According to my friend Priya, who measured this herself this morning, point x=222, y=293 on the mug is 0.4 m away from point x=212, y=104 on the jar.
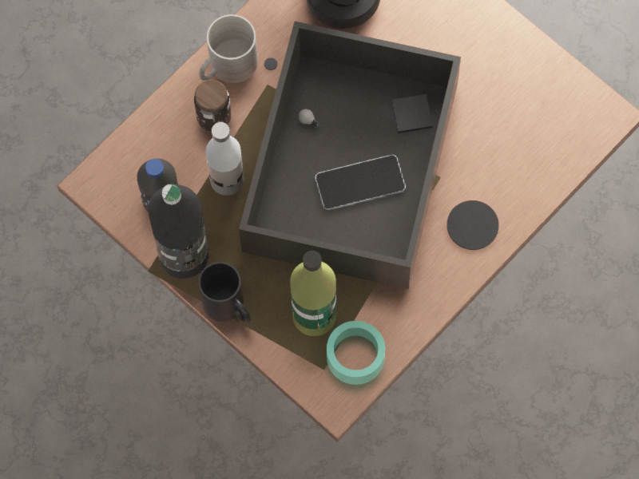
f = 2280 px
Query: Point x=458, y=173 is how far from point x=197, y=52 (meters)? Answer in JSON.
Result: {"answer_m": 0.6}
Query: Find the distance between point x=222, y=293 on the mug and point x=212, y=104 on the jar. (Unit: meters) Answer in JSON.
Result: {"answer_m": 0.4}
